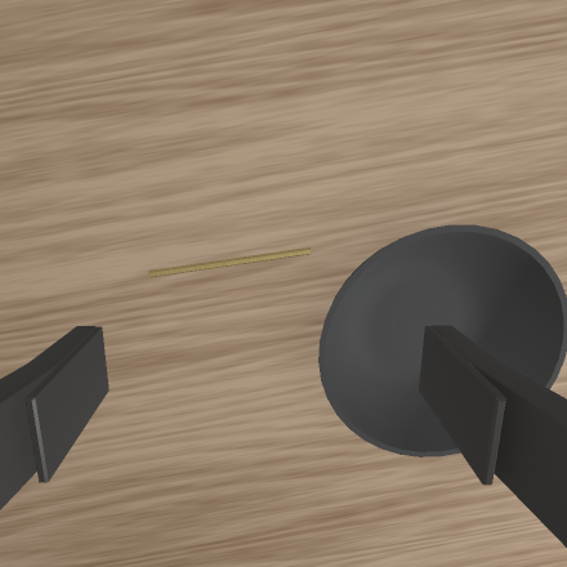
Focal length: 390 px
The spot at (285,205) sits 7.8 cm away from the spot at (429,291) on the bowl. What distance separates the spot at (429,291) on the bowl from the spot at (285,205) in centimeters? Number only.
7.8
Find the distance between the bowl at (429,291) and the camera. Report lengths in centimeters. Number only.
18.6
